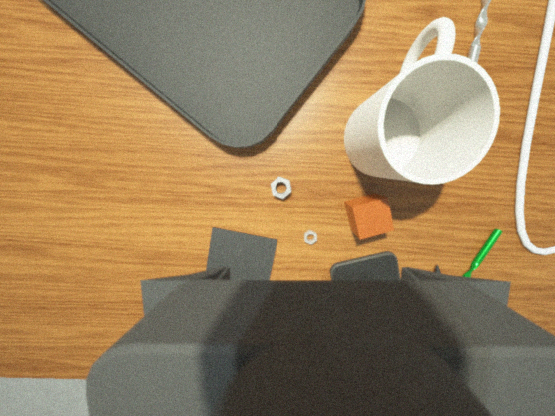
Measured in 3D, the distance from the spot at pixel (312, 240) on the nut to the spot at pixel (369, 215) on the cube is 66 mm.
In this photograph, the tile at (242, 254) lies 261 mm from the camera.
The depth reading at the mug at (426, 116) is 211 mm.
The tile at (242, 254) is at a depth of 261 mm.
